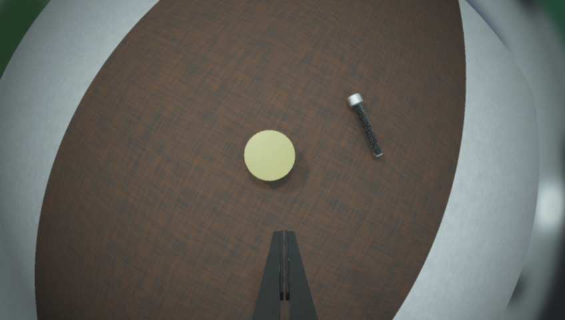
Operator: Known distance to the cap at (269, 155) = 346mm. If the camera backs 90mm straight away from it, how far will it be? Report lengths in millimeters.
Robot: That comes to 436mm.
